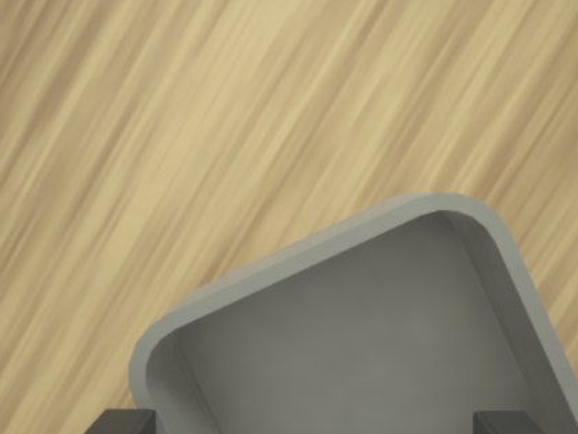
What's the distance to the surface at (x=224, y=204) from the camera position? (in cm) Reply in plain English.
The camera is separated from the surface at (x=224, y=204) by 16.7 cm.

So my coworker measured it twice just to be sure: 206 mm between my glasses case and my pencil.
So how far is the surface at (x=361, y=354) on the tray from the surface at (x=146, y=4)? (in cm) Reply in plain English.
As the crow flies, the surface at (x=361, y=354) on the tray to the surface at (x=146, y=4) is 15.8 cm.

